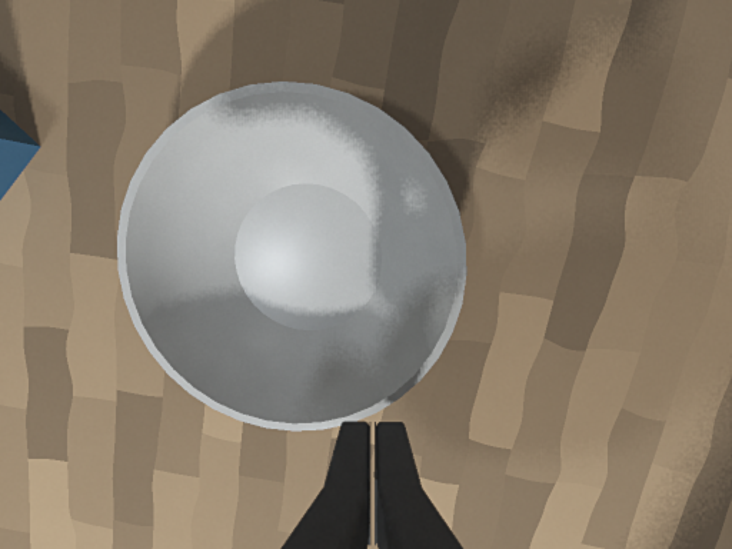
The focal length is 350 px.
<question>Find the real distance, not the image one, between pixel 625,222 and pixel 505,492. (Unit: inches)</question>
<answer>Around 5.4 inches, point to point.</answer>
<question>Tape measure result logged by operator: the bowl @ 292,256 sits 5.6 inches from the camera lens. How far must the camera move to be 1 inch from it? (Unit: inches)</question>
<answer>That comes to 4.6 inches.</answer>
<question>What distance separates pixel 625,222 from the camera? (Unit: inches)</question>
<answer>Depth: 5.4 inches.</answer>
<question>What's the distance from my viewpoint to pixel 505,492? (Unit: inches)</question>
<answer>That's 6.4 inches.</answer>
